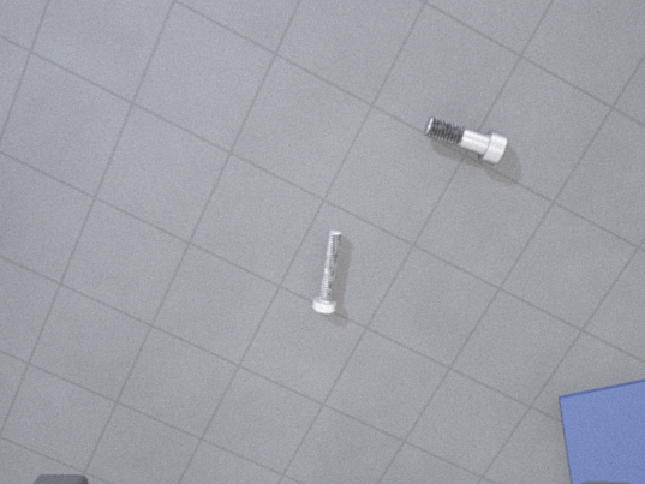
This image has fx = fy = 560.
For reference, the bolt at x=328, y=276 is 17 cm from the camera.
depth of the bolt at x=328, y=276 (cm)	17
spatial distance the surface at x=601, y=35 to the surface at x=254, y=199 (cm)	10.9
